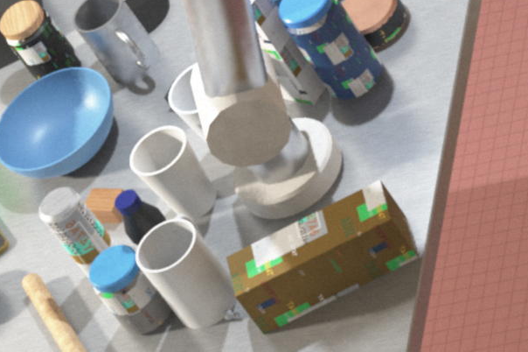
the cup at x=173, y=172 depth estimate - 509 centimetres
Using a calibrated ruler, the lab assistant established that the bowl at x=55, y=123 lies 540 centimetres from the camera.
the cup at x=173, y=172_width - 7 centimetres
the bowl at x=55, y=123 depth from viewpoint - 540 centimetres
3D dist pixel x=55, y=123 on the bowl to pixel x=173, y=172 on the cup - 35 centimetres
